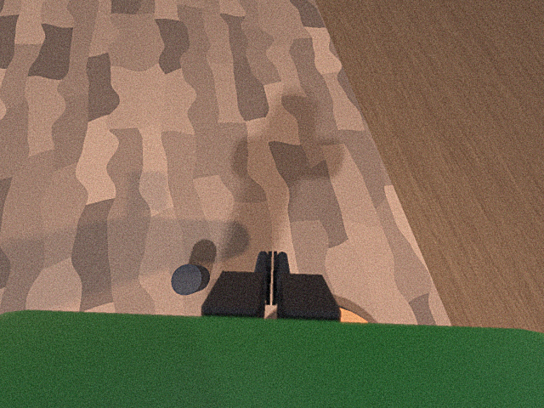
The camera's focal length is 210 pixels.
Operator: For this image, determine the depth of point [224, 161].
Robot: That's 13.1 inches.
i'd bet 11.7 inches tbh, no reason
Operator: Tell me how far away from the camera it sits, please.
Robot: Roughly 13.1 inches.
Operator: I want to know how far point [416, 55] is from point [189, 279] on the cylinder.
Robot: It comes to 94.7 inches.
